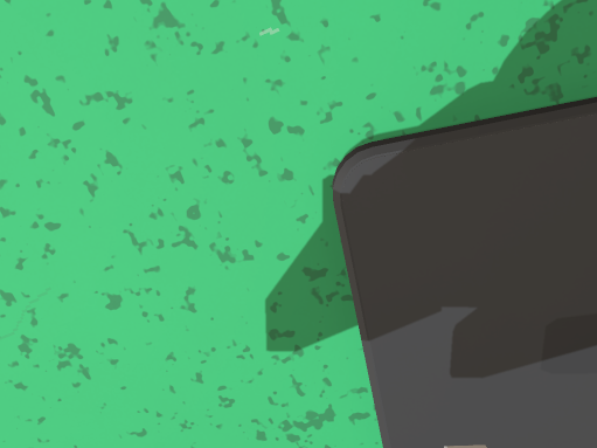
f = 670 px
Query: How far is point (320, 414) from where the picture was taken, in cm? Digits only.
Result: 17.1
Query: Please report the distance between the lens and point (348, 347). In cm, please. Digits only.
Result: 16.4
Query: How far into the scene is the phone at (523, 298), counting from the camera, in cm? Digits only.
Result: 15
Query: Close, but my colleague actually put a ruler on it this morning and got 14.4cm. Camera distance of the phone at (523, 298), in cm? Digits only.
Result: 14.4
